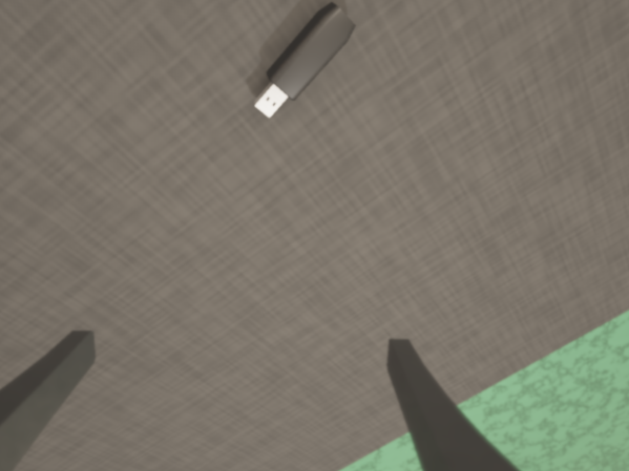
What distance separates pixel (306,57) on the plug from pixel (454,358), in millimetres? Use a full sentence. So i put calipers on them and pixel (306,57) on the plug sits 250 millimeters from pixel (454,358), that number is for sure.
The segment joining pixel (306,57) on the plug and pixel (454,358) has a length of 250 millimeters.
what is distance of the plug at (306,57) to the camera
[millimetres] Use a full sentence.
Measured from the camera, the plug at (306,57) is 184 millimeters away.
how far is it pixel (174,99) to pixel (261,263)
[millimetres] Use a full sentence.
Taking depth into account, pixel (174,99) and pixel (261,263) are 99 millimeters apart.
